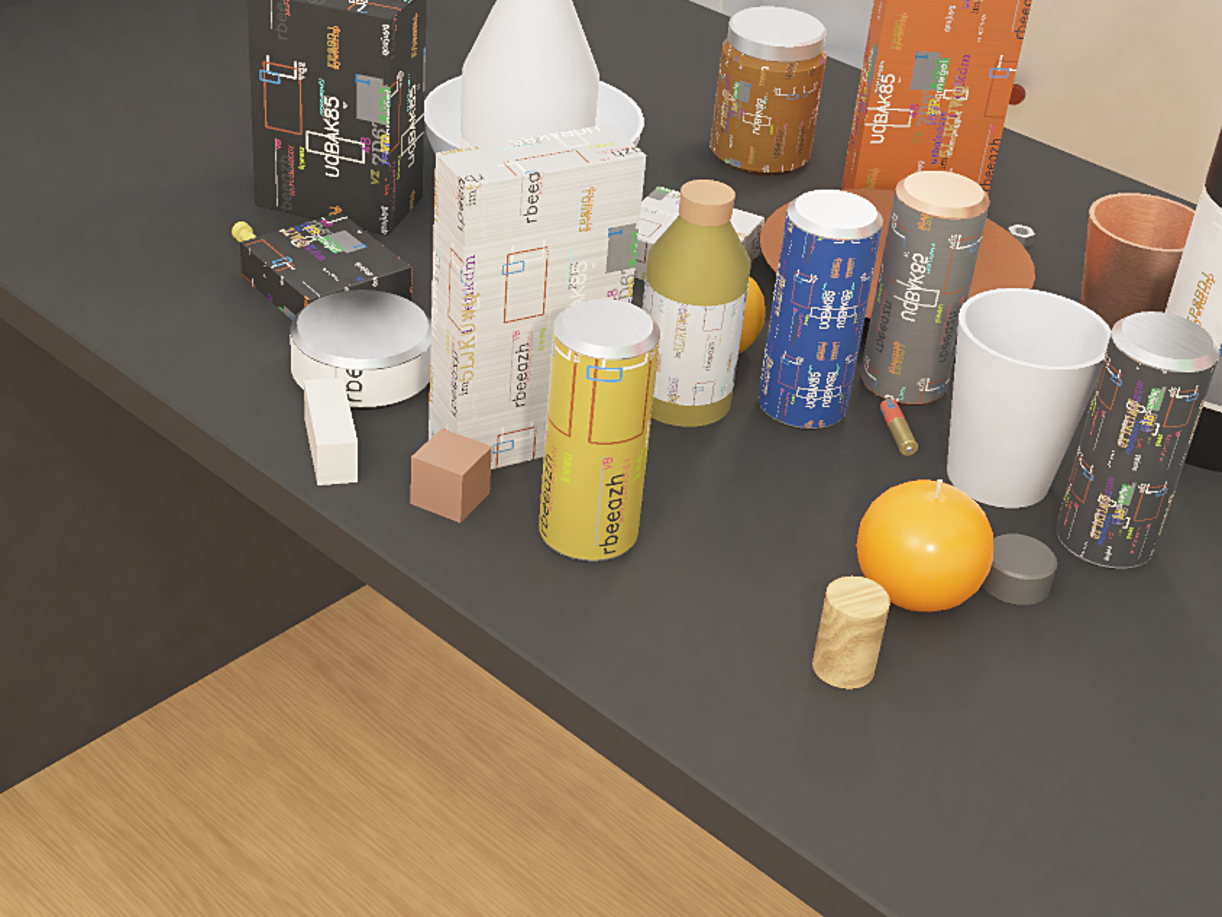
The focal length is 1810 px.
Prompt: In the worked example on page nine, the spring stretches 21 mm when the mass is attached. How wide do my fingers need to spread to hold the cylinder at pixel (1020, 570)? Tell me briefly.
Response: Looks like 32 mm.

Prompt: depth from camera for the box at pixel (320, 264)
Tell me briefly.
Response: I'd estimate 1134 mm.

